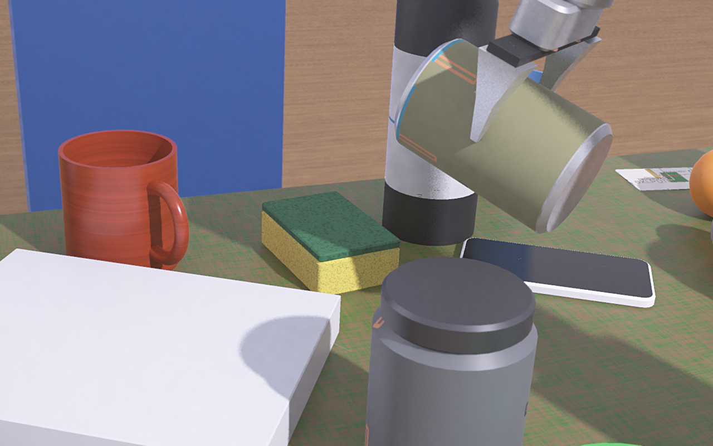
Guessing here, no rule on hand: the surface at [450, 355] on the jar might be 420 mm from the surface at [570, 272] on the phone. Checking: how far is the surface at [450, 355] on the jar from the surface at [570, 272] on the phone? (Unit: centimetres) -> 30.6 cm
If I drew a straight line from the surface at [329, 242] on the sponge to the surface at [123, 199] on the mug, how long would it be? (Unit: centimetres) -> I'd say 14.4 cm.
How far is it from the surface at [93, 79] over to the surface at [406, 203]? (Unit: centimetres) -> I get 134.1 cm.
